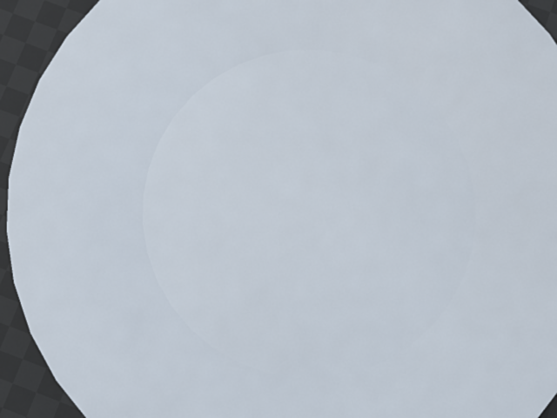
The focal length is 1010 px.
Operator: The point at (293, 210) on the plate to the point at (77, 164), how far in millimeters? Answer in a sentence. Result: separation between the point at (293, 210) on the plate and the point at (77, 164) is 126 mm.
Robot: The Euclidean distance from the point at (293, 210) on the plate to the point at (77, 164) measures 126 millimeters.
